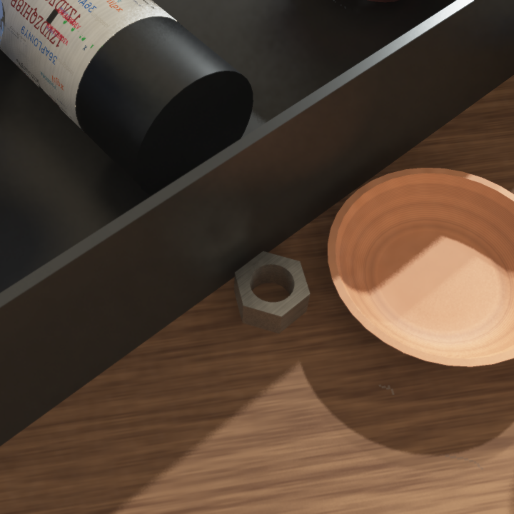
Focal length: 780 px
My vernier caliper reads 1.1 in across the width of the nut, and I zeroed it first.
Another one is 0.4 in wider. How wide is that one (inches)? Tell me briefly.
That would be 1.5 in.

